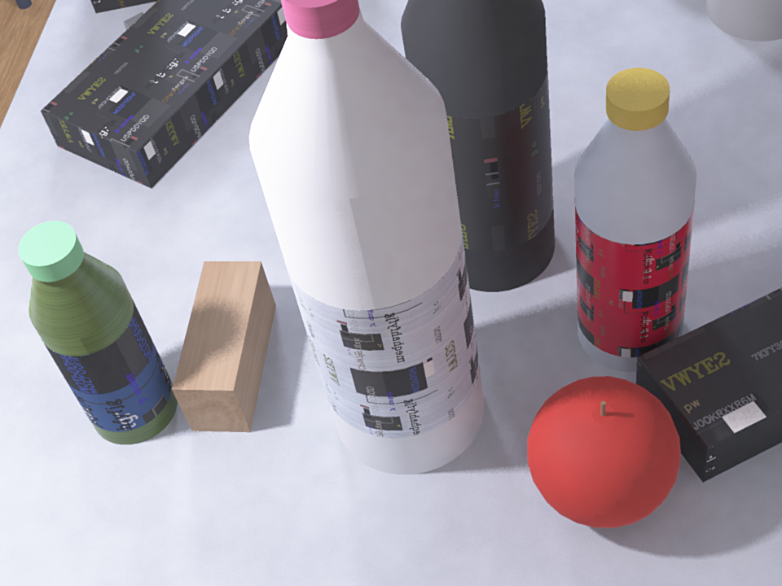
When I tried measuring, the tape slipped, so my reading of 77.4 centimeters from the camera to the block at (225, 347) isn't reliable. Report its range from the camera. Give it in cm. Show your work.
Physical span ≈ 10.4 cm
Edge pixels: (207, 430), (241, 261)
Span in pixels = √((241 - 207)² + (430 - 261)²) = 172 px
Focal length ≈ 1260 px
Distance = focal length · physical span / span in pixels = 1260 · 10.4 / 172 = 76.2 cm
